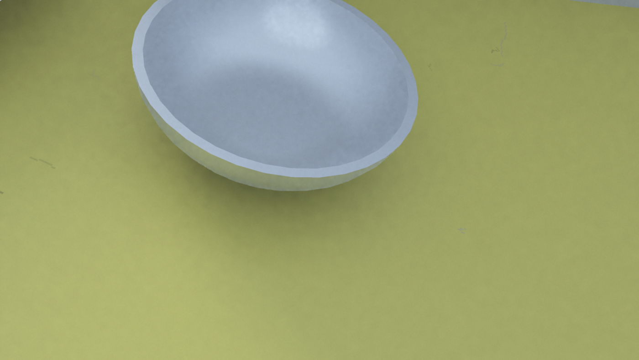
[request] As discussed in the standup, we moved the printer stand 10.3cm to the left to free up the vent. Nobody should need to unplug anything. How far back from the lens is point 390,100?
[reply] ~25.1cm
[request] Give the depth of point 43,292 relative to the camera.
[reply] ~20cm
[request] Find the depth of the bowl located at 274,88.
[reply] ~26.1cm
